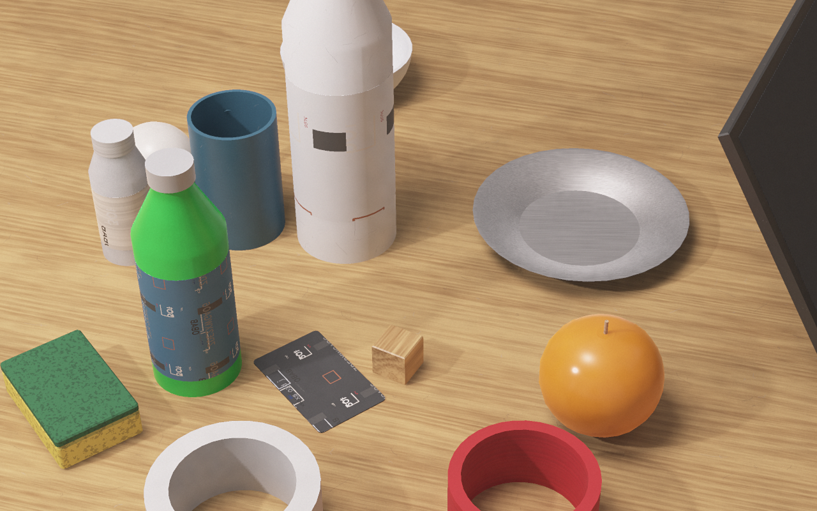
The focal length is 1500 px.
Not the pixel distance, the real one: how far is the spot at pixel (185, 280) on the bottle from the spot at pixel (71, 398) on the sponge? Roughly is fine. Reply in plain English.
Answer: I get 11 centimeters.
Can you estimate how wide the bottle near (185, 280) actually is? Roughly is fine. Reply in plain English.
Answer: About 6 centimeters.
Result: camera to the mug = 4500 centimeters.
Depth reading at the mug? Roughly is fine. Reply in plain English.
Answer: About 108 centimeters, going by the photo. Is 4500 centimeters a typo?
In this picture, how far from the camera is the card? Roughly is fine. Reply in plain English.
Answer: About 102 centimeters from the camera.
